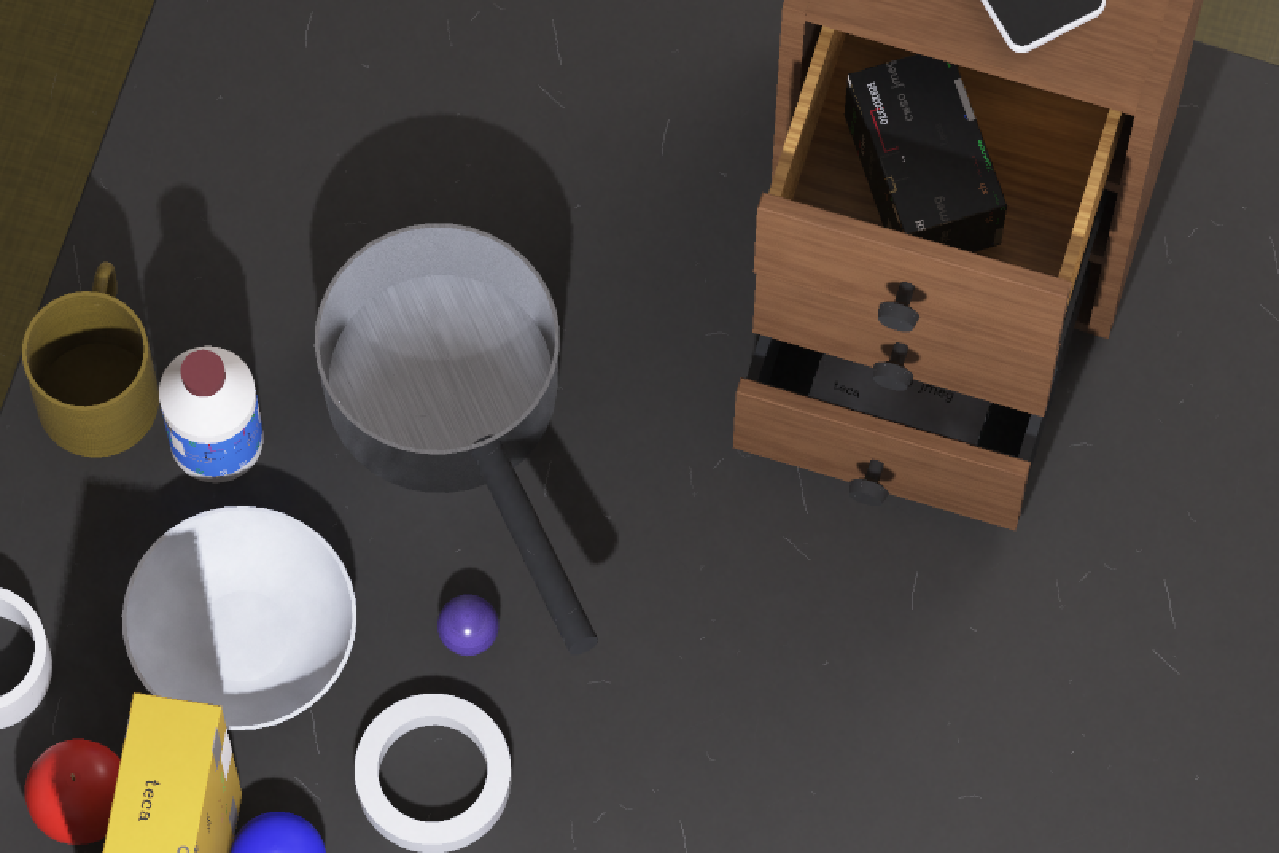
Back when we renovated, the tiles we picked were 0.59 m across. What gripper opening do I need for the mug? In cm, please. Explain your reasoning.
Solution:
Depth ≈ 424.0 cm
Endpoints: (29, 382), (148, 346)
Apparent size = sqrt((148 - 29)^2 + (382 - 346)^2) = 124 px
Focal length ≈ 6030 px
Real size = depth * apparent size / focal length = 424.0 * 124 / 6030 = 8.7 cm
